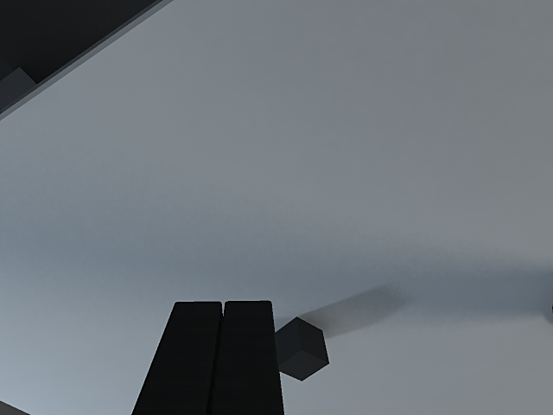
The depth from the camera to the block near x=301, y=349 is 26.1 centimetres.
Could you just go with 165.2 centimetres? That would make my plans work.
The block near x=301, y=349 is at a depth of 26.1 centimetres.
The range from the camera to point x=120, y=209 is 21.4 centimetres.
